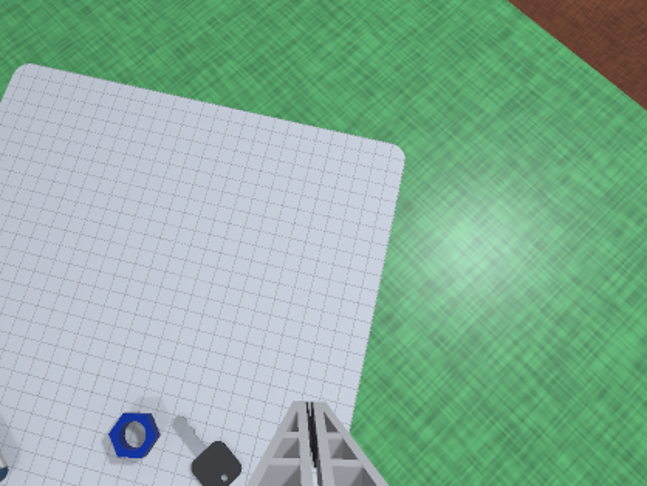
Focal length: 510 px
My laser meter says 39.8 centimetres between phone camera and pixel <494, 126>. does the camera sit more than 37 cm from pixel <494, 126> Yes.
